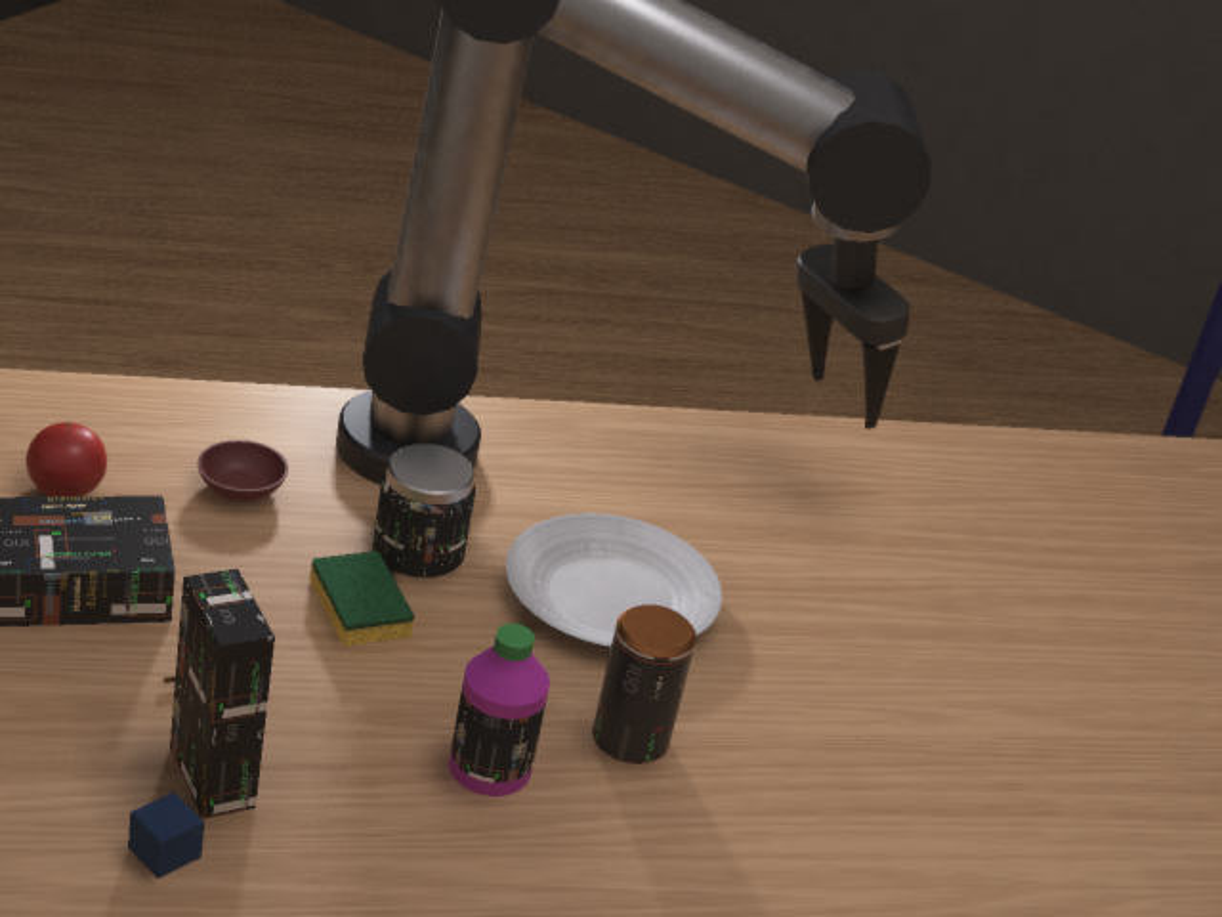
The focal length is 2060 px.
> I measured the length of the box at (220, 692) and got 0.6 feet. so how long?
0.6 feet
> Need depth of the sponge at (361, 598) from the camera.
roughly 5.6 feet
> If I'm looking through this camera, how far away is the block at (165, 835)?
roughly 4.7 feet
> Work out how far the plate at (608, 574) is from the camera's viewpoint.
roughly 6 feet
